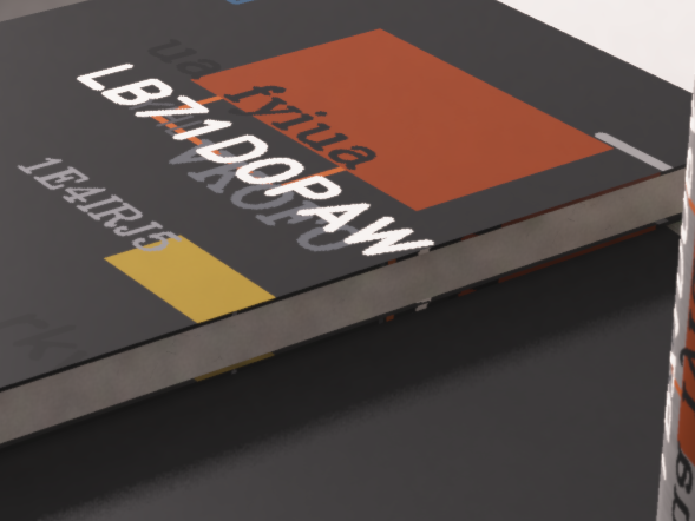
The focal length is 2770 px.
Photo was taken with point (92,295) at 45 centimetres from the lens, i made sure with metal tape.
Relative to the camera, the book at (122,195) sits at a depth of 48 centimetres.
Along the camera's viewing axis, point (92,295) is 45 centimetres out.
